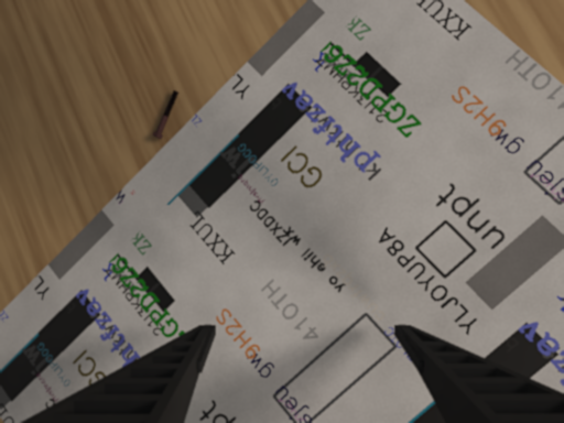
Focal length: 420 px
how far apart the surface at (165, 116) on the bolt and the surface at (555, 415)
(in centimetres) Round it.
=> About 18 cm.
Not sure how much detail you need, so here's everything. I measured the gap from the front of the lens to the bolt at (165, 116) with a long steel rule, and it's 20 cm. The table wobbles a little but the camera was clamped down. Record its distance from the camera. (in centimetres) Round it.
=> 20 cm.
